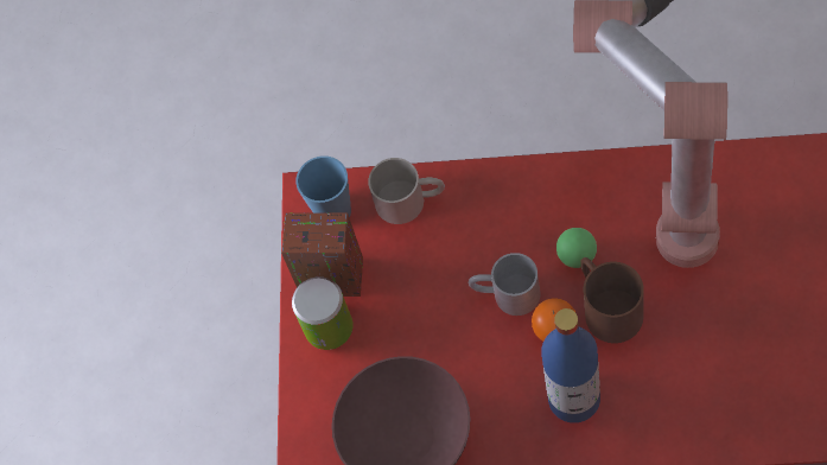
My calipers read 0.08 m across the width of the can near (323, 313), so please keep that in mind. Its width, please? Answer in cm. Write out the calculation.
Real span ≈ 8.0 cm (from the question)
Answer: 8.0 cm
